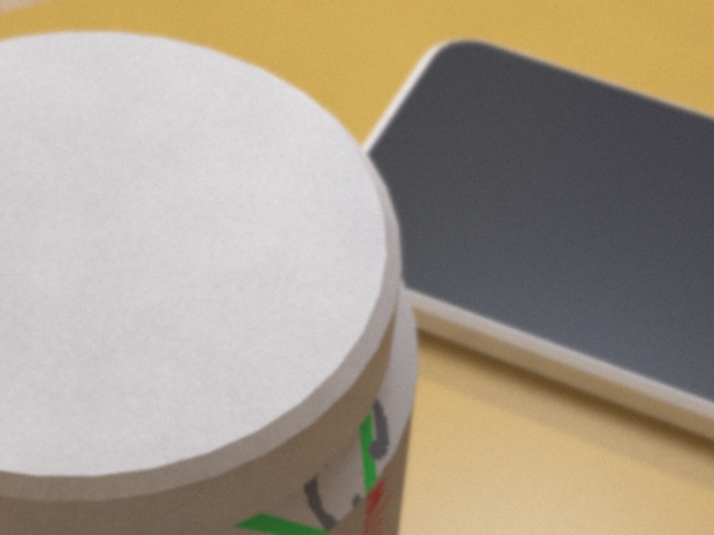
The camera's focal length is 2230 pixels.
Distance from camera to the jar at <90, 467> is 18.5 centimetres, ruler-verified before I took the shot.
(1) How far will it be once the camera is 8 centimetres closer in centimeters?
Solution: 10.5 centimetres
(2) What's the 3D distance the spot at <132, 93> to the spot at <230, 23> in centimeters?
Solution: 12.9 centimetres
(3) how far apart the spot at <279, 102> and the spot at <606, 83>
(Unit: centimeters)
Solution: 12.2 centimetres
